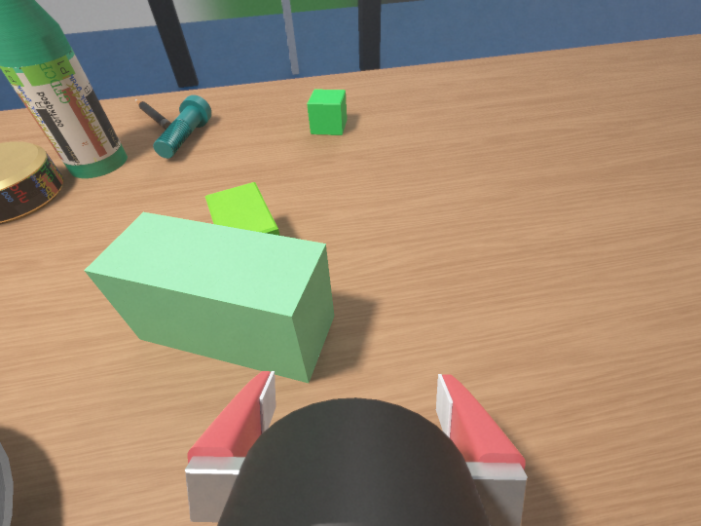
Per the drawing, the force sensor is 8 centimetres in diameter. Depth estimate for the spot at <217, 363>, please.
Along the camera's viewing axis, the spot at <217, 363> is 22.6 centimetres out.
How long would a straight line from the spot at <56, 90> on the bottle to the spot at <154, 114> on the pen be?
A string stretched from the spot at <56, 90> on the bottle to the spot at <154, 114> on the pen would measure 12.8 centimetres.
